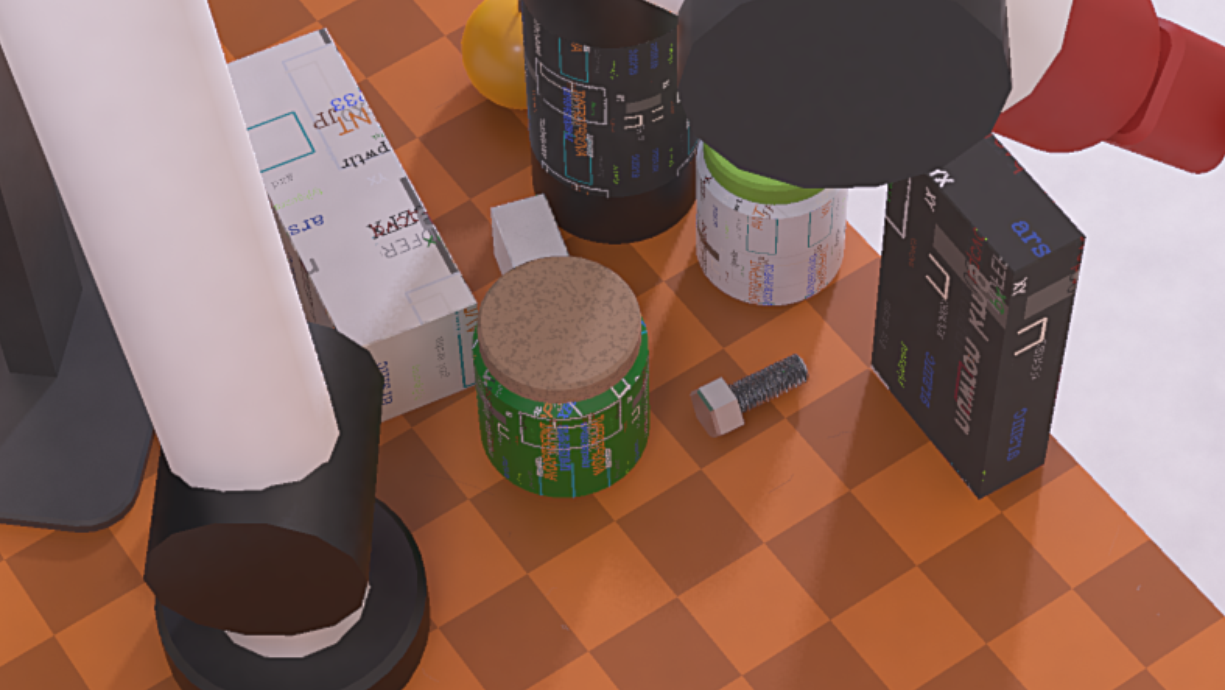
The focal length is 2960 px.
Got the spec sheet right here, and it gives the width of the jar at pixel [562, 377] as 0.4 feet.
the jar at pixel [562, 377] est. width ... 0.4 feet
